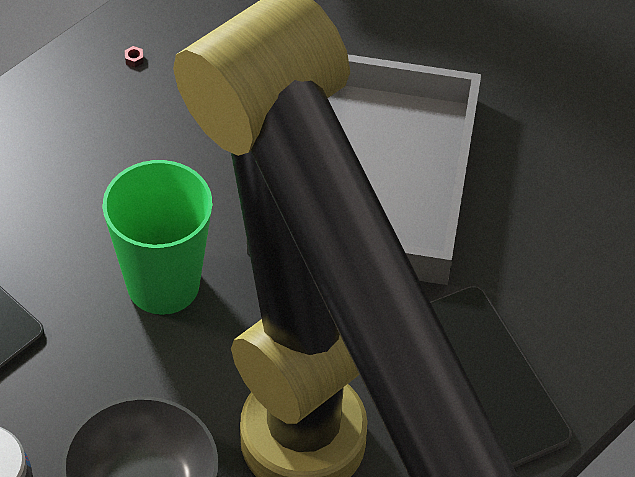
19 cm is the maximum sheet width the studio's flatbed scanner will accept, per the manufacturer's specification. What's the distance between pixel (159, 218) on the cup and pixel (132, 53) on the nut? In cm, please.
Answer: 22.4
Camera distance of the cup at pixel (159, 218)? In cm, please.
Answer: 151.5
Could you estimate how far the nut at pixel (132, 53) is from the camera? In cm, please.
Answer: 167.6
